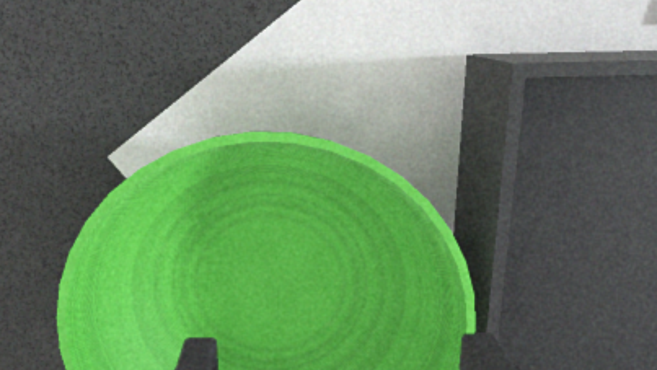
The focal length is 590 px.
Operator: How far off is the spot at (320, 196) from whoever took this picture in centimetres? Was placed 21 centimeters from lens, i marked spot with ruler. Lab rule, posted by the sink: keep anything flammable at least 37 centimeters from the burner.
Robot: 21
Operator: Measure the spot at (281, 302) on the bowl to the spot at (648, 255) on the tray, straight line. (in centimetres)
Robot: 14.1
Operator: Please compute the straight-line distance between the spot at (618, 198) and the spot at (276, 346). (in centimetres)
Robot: 14
